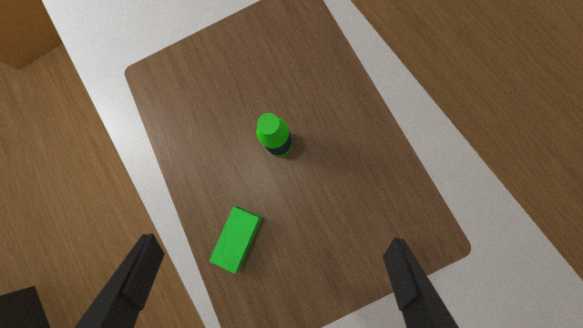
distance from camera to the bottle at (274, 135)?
0.336 m.
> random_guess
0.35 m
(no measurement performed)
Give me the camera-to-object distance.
Roughly 0.336 m.
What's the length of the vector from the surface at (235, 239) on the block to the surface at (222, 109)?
Around 0.233 m.
